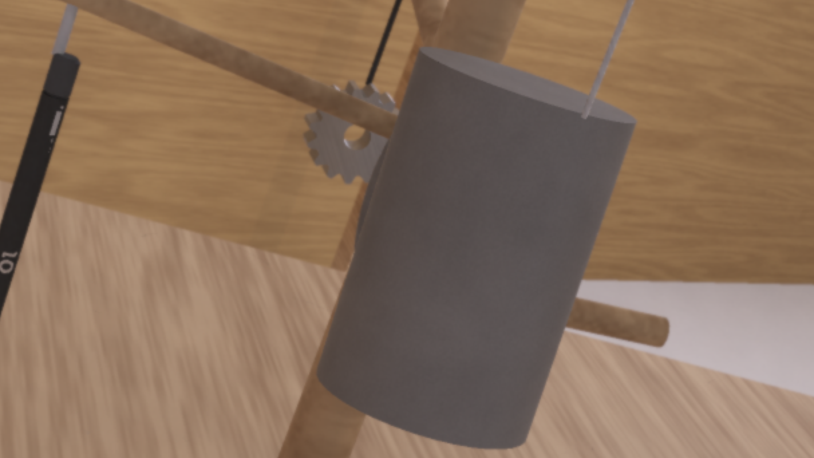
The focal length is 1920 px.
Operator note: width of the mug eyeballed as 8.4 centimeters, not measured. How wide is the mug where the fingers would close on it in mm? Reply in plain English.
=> 66 millimeters
